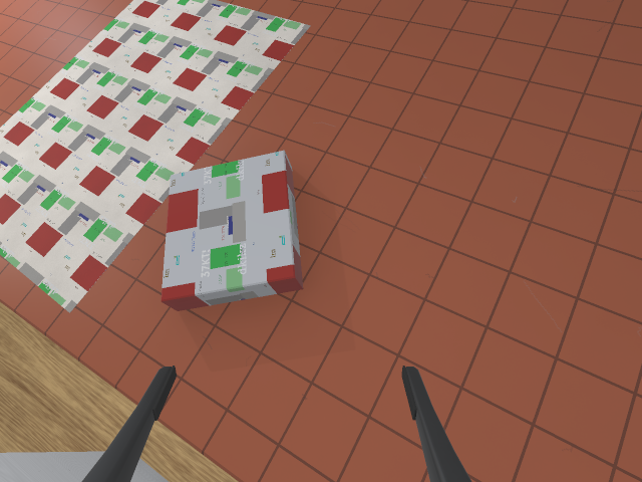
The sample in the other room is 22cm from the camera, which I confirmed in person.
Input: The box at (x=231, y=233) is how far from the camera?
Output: Along the camera's viewing axis, the box at (x=231, y=233) is 25.7cm out.
